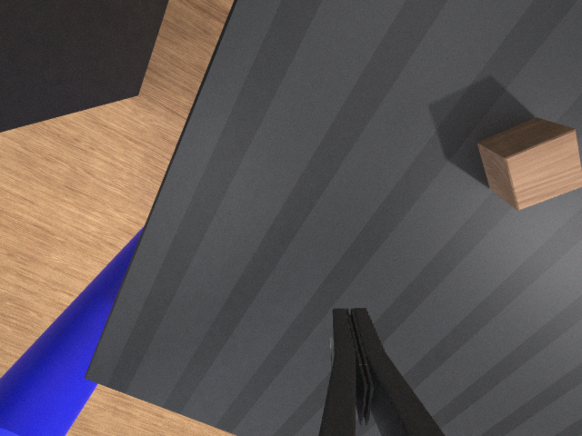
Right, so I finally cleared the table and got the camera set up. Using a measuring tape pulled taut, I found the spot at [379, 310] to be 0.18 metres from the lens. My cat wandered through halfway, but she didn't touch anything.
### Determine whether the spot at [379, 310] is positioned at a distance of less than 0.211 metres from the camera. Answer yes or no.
Yes

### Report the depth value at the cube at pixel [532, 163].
It's 0.119 metres away.

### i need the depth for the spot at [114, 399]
1.133 metres from the camera.

